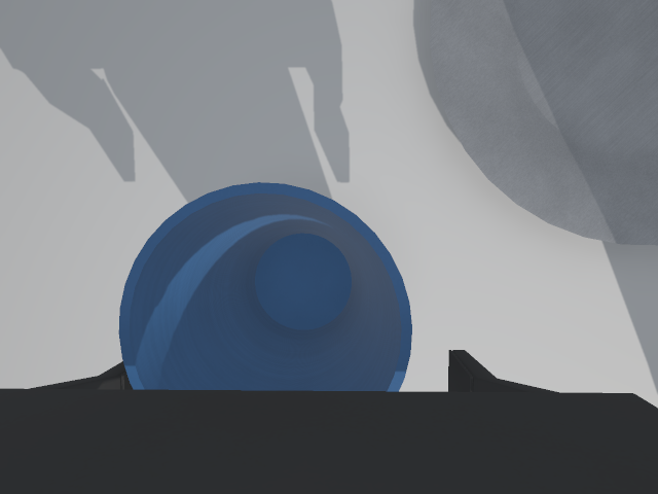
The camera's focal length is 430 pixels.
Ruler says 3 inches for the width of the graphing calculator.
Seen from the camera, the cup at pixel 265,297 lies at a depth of 9 inches.
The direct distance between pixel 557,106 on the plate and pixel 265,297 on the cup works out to 7 inches.
